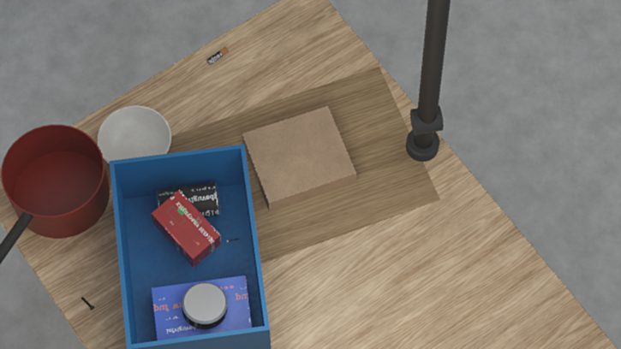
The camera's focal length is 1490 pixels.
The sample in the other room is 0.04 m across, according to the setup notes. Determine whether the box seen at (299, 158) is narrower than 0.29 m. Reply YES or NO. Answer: YES
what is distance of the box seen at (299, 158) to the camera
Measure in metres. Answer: 3.01 m
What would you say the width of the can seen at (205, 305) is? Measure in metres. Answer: 0.08 m
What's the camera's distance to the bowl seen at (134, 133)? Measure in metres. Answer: 3.07 m
